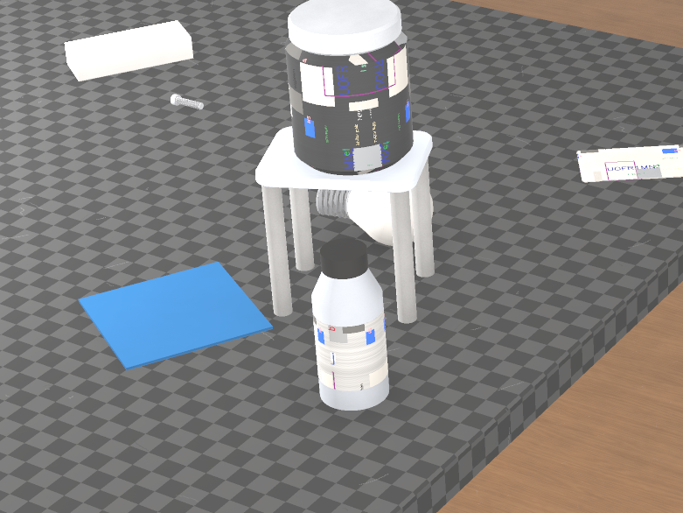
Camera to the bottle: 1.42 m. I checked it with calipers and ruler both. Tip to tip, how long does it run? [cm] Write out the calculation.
Depth ≈ 142.0 cm (as stated)
Edges: (342, 238), (355, 410)
Span in the image = √((355 - 342)² + (410 - 238)²) = 172 px
Focal length ≈ 2190 px
Real span = depth × span in the image / focal length = 142.0 × 172 / 2190 = 11.2 cm
